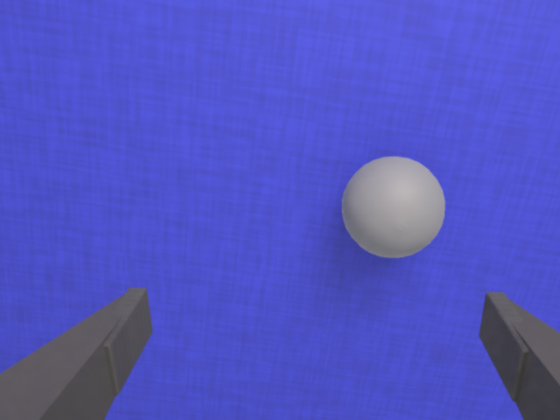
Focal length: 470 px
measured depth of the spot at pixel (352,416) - 353 mm
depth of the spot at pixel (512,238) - 292 mm
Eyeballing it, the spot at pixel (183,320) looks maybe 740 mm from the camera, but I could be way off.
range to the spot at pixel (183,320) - 333 mm
